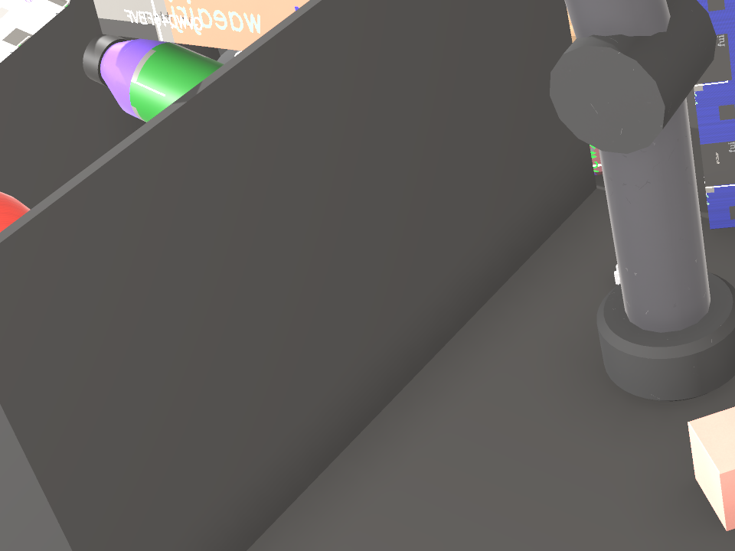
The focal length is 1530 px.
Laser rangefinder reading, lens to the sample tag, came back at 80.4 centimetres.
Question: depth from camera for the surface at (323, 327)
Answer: It's 73.9 centimetres away.

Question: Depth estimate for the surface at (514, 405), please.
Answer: Its depth is about 77.1 centimetres.

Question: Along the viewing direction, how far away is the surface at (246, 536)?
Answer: Its depth is about 73 centimetres.

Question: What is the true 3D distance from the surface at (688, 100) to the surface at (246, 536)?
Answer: That's roughly 42.2 centimetres.

